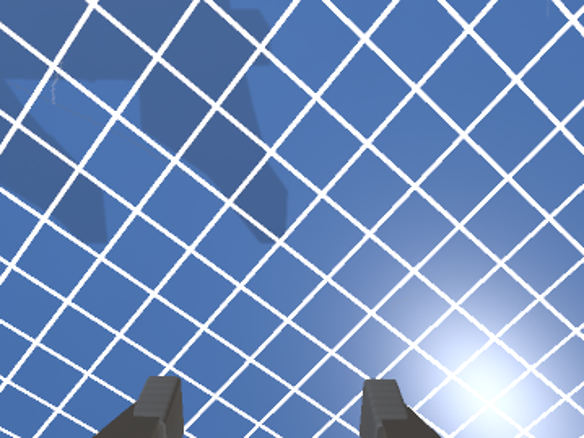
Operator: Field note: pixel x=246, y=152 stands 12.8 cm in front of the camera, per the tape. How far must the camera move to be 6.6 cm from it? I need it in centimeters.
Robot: 6.2 cm
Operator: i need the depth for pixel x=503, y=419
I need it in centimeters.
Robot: 15.9 cm
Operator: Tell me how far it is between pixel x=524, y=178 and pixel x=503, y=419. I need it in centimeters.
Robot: 8.4 cm
